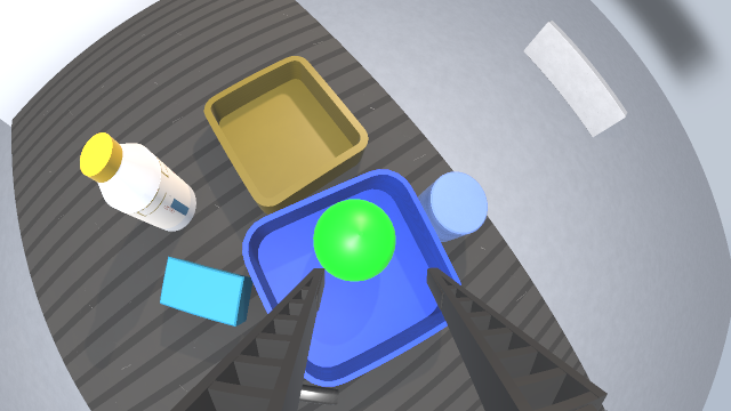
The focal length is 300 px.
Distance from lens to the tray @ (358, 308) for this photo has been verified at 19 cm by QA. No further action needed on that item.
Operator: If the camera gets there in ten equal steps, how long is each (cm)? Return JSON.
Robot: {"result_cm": 1.9}
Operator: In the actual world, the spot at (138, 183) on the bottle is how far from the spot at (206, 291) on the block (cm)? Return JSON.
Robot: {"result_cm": 7.3}
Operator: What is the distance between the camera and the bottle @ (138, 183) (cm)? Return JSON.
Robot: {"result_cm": 12}
